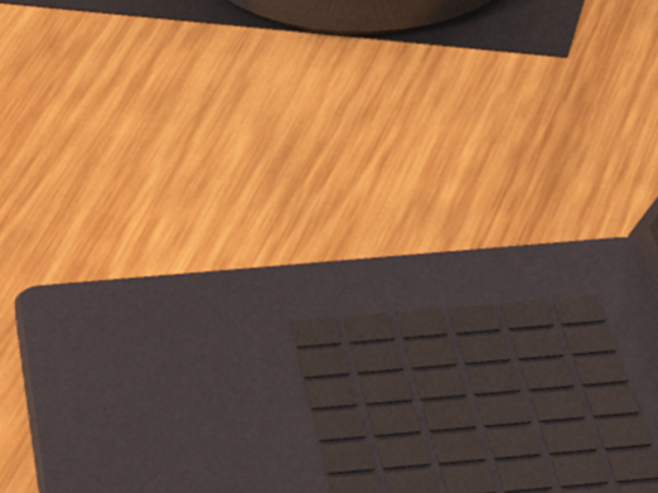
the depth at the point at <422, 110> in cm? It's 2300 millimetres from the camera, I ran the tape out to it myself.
230 cm

